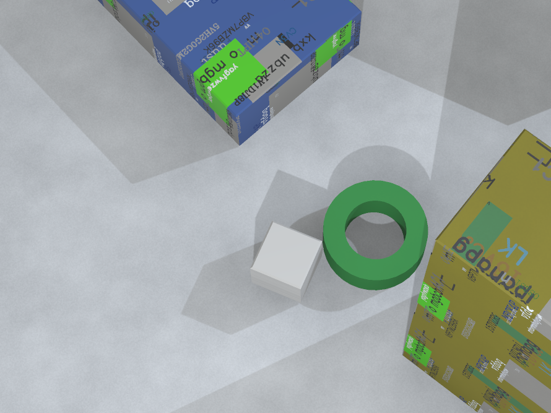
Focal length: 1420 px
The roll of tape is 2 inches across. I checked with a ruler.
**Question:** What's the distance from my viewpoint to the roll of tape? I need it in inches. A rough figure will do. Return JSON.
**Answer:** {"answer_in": 28}

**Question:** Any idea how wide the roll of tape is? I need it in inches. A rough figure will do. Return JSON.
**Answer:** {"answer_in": 2}

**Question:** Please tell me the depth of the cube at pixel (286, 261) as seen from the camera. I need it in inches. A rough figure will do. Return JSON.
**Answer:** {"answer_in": 27}

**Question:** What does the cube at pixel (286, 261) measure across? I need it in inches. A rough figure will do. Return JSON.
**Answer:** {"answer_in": 1}

